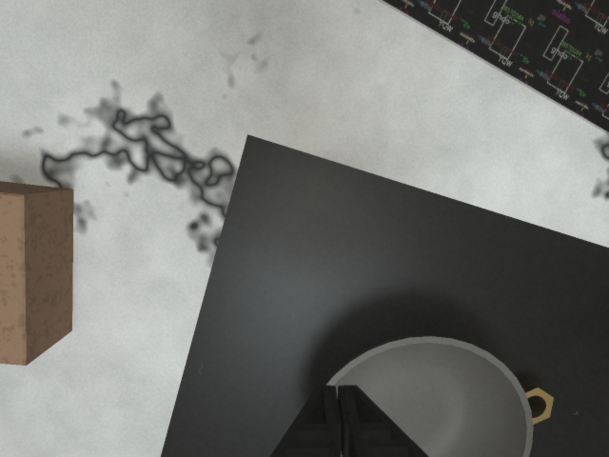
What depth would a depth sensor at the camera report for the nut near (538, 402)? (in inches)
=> 7.4
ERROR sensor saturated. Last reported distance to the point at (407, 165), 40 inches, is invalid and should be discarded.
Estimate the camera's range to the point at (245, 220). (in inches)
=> 6.6
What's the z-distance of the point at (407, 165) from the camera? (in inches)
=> 6.6
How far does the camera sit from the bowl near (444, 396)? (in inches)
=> 7.3
